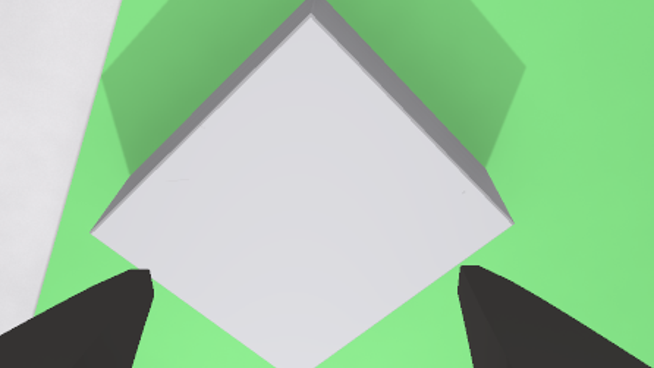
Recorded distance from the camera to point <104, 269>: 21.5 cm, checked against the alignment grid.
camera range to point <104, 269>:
21.5 cm
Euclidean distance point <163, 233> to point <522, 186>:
12.2 cm
